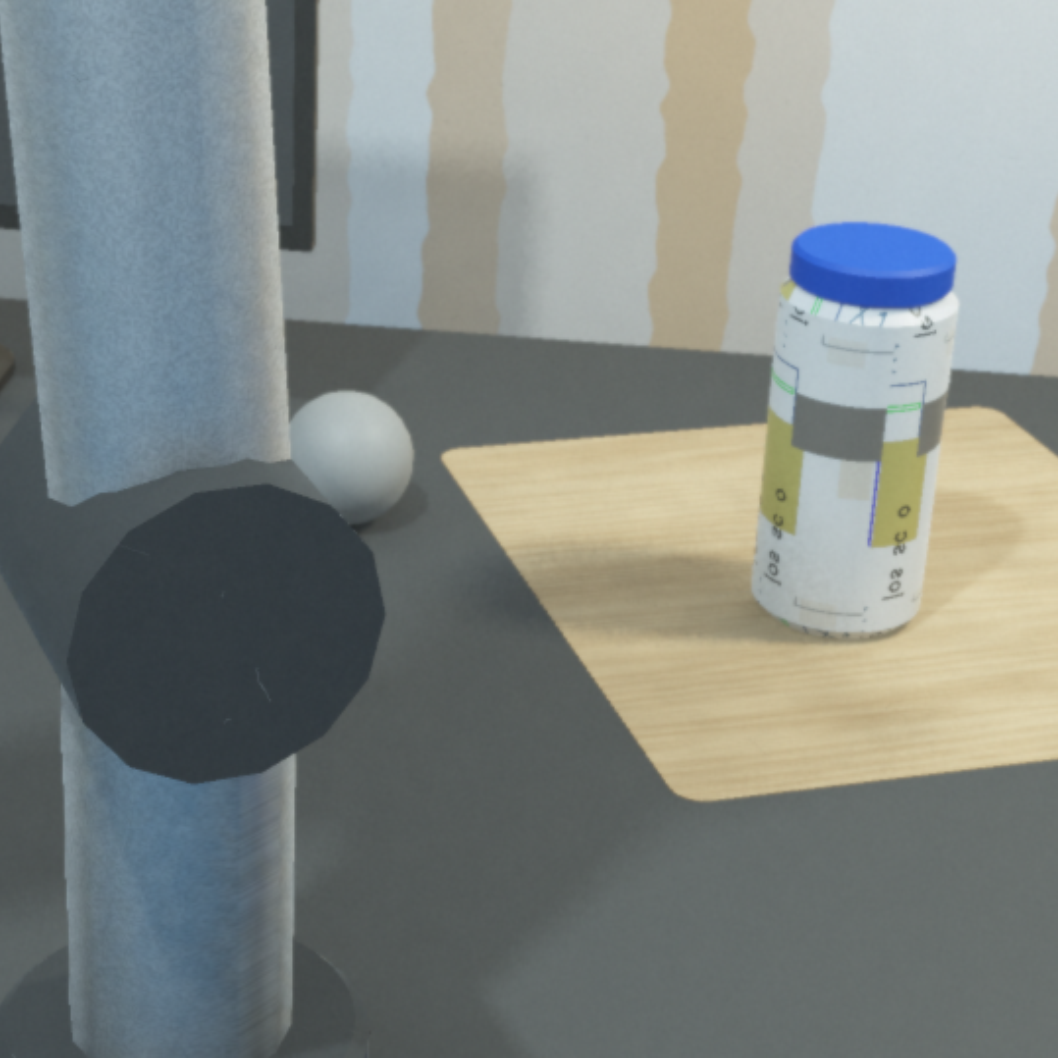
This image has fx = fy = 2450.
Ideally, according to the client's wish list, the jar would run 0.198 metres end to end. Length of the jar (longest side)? 0.161 metres.
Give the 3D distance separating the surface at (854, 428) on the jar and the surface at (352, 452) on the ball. 0.212 metres.
